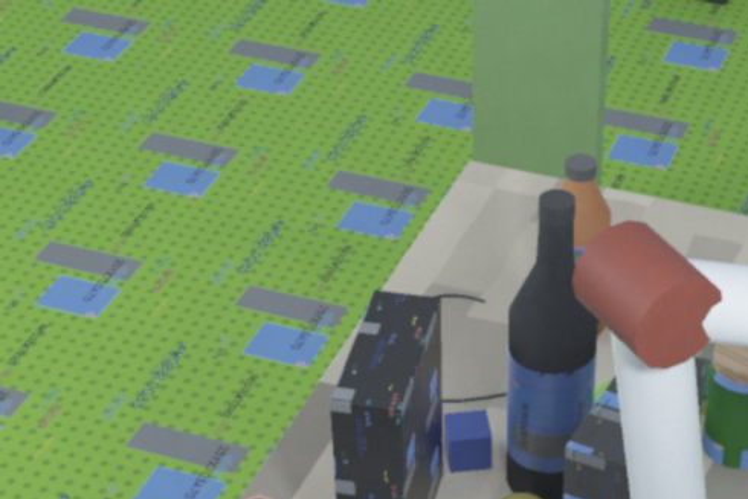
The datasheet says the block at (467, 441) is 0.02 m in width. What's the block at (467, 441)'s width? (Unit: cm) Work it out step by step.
Real span = 2.0 cm, as given
No estimate is needed, so the answer is 2.0 cm.
